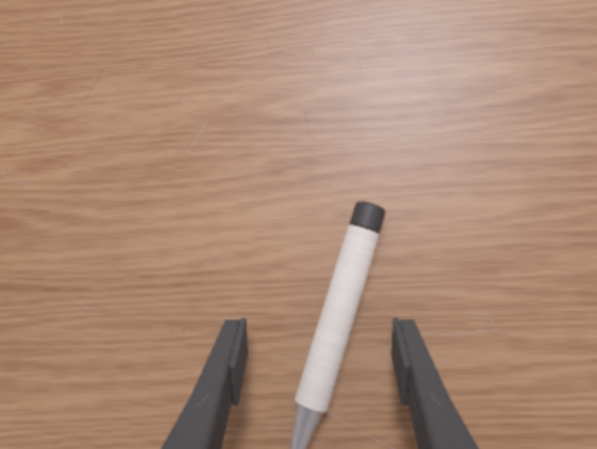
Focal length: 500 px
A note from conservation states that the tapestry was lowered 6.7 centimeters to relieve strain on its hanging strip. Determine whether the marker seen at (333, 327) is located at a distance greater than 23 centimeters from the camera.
No.
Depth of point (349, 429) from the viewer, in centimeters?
17.5
